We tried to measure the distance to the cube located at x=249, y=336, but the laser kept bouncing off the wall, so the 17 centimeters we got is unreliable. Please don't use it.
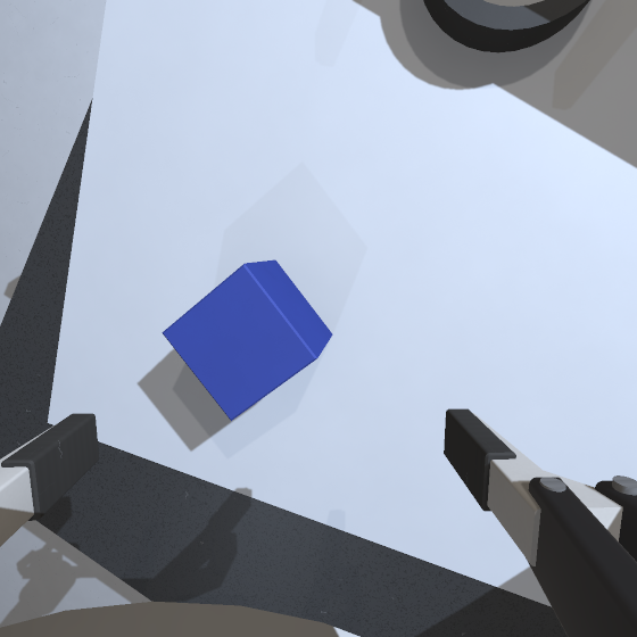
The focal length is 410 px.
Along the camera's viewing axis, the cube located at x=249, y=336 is 21 centimeters out.
